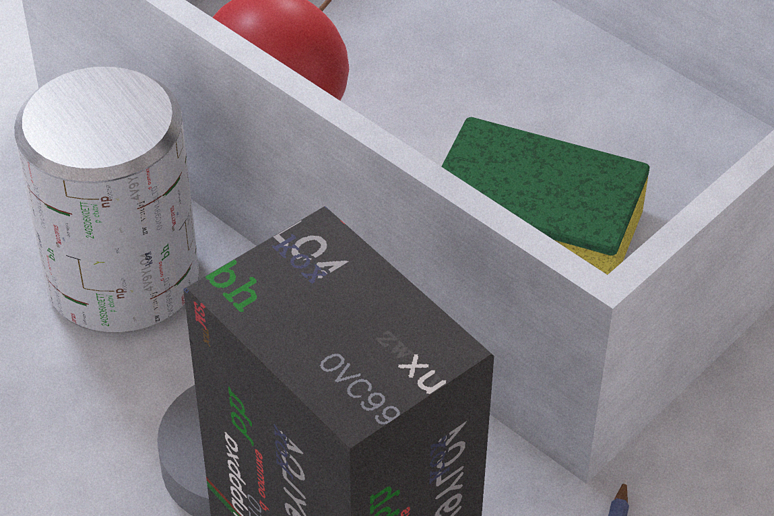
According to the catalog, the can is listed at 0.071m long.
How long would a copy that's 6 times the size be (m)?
0.426m
